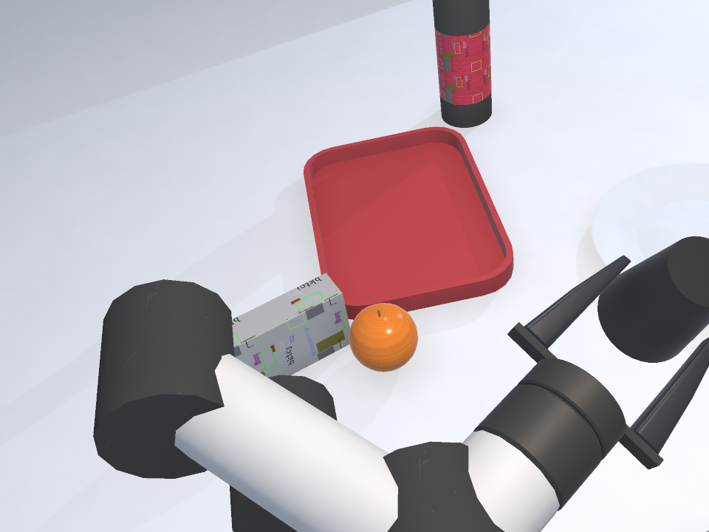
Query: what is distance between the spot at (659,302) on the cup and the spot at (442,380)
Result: 35.5 cm
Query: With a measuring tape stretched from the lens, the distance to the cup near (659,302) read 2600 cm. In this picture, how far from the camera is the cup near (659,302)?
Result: 2600 cm can't be right. It looks like about 53.7 cm.
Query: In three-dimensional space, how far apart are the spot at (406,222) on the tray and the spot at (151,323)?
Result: 57.8 cm
